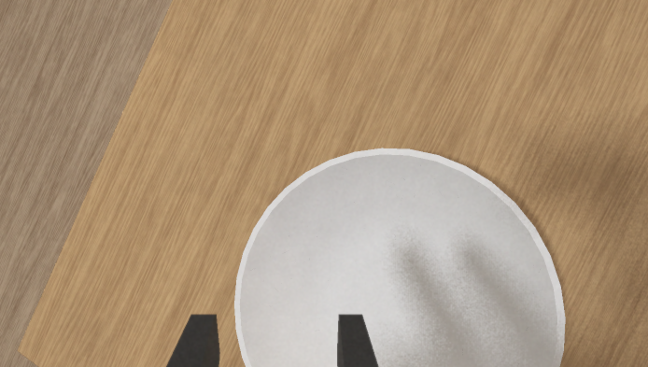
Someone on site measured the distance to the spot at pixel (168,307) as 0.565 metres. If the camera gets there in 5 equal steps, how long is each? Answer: 0.113 metres.
